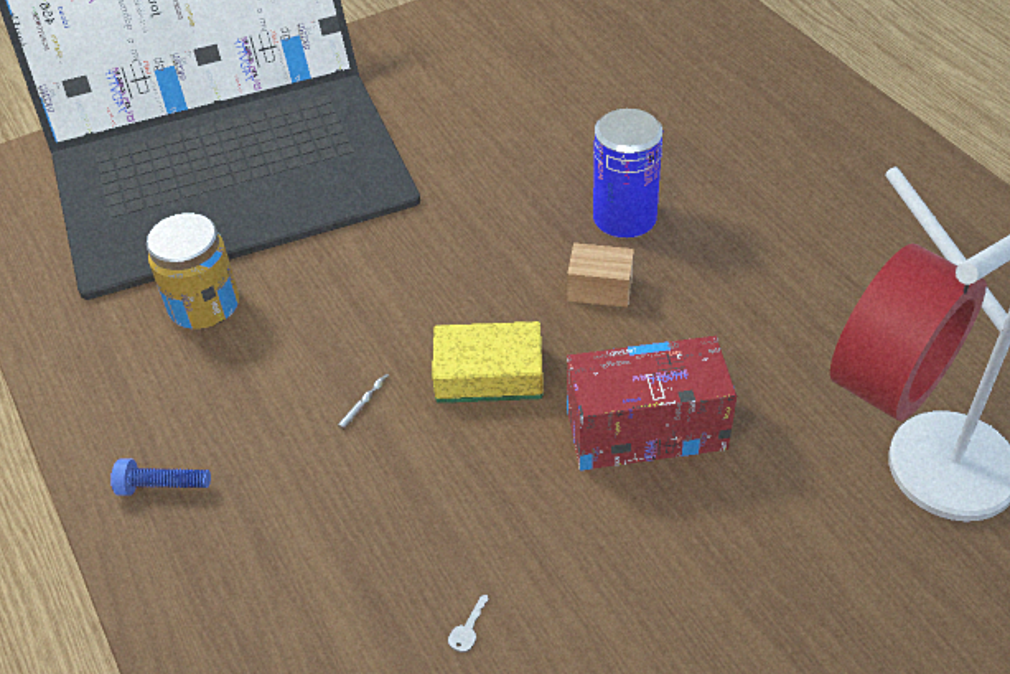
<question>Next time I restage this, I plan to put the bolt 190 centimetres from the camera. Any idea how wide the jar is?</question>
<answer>approx. 6.6 centimetres</answer>
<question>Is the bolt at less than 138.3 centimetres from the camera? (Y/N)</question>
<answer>Y</answer>
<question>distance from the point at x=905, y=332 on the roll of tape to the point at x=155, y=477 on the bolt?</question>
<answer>approx. 62.9 centimetres</answer>
